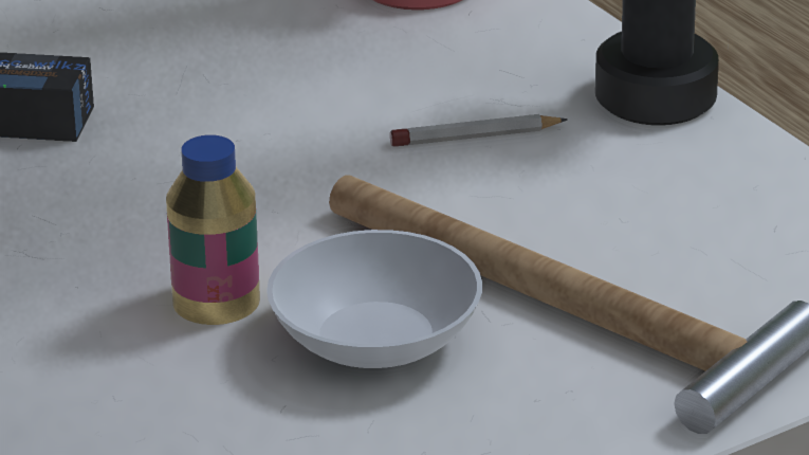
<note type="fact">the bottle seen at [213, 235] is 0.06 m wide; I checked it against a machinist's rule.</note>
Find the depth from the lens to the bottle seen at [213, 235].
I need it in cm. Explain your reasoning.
Physical span = 6.0 cm (as stated)
Edges: (169, 232), (256, 227)
Span in pixels = √((256 − 169)² + (232 − 227)²) = 87 px
Focal length ≈ 2740 px
Depth = focal length × physical span ÷ span in pixels = 2740 × 6.0 ÷ 87 = 189.0 cm
